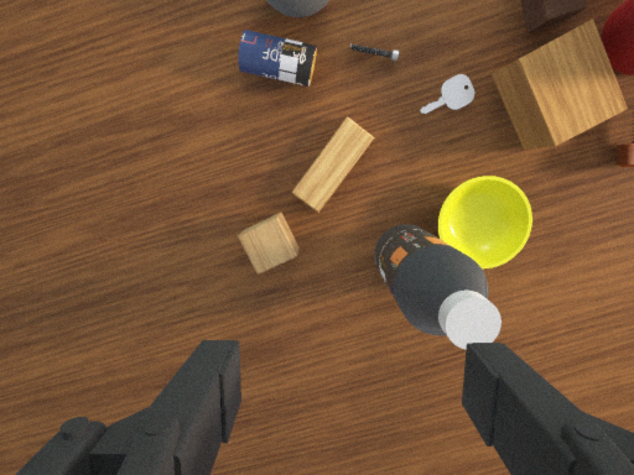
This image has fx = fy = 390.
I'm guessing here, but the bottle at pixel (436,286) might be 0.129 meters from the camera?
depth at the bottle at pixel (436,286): 0.238 meters.
